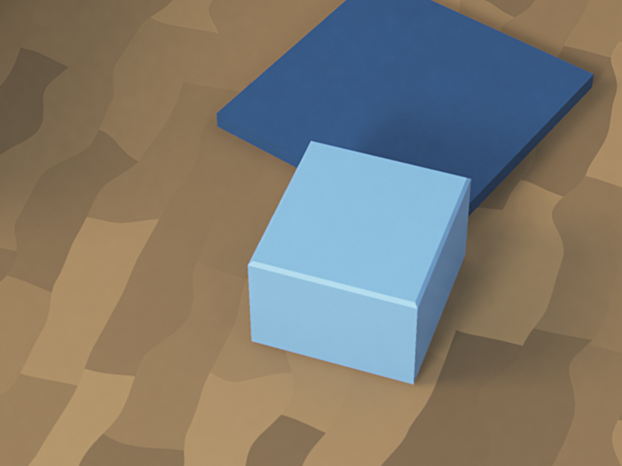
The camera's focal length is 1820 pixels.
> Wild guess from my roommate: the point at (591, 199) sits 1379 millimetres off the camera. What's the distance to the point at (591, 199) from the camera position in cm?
57.9
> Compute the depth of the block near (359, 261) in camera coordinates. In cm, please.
51.3
